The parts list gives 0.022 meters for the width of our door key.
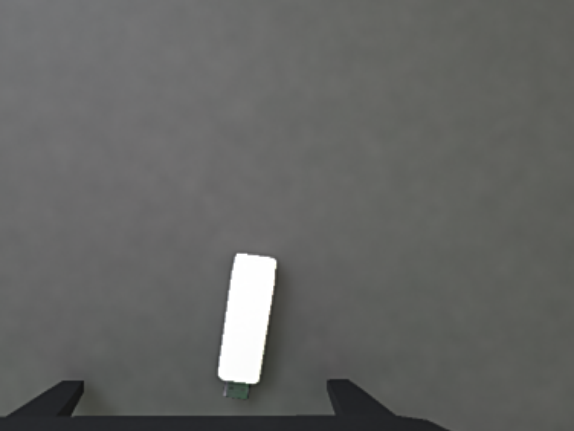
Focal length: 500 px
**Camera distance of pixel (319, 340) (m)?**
0.164 m

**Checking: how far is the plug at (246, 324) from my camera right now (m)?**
0.153 m

